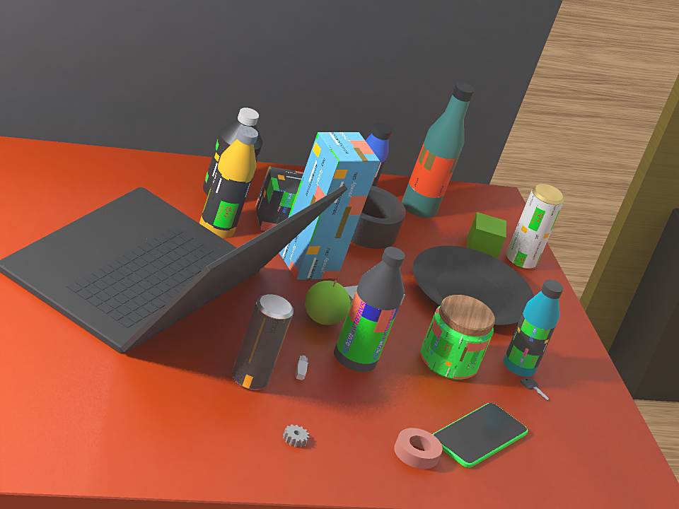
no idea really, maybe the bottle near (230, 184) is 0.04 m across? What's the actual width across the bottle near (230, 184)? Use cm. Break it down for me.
Distance ≈ 361.8 cm
Edge pixels: (215, 175), (249, 186)
Size in pixels = √((249 − 215)² + (186 − 175)²) = 36 px
Focal length ≈ 2440 px
Real size = distance × size in pixels / focal length = 361.8 × 36 / 2440 = 5.3 cm
